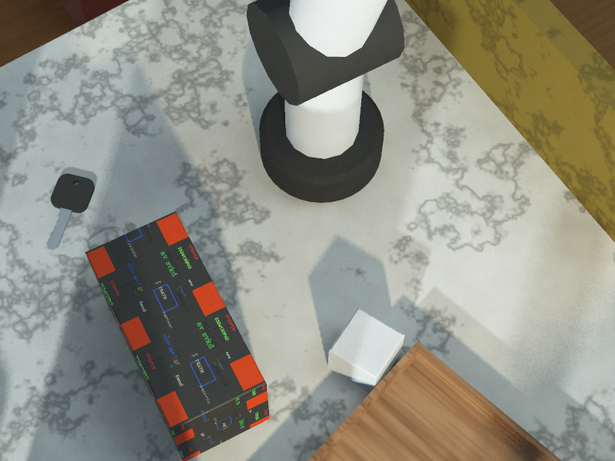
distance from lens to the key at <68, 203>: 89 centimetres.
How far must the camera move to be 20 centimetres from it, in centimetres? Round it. That would be 69 centimetres.
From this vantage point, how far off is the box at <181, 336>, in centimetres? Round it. The distance between the lens and the box at <181, 336> is 75 centimetres.
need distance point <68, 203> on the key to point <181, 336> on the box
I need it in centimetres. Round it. The direct distance between point <68, 203> on the key and point <181, 336> on the box works out to 19 centimetres.
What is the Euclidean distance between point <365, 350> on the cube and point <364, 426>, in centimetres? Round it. A straight line from point <365, 350> on the cube to point <364, 426> would be 6 centimetres long.
